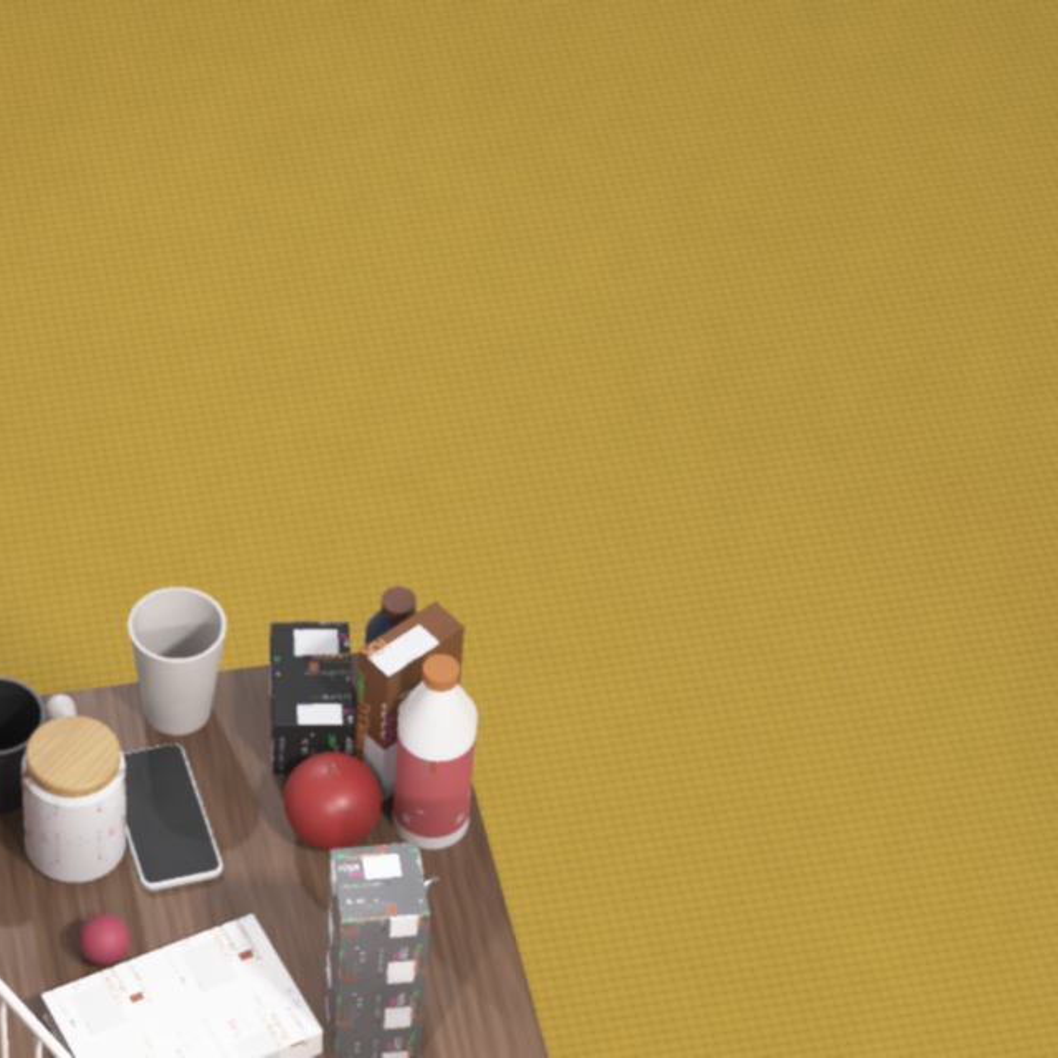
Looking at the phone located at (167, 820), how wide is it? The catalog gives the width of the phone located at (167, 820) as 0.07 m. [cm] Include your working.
True span = 7.0 cm (given)
There's nothing to calculate: the width is 7.0 cm.
